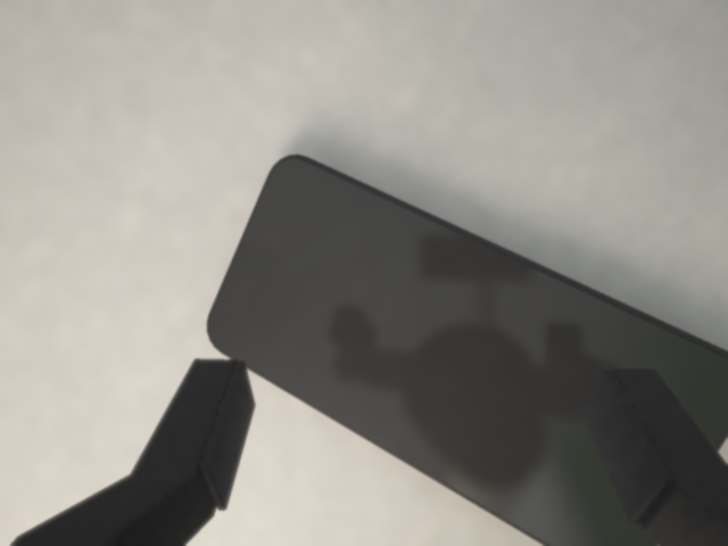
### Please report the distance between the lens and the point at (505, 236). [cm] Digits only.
13.5

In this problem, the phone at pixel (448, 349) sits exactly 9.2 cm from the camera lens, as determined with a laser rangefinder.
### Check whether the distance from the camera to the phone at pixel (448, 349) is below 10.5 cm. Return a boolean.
true

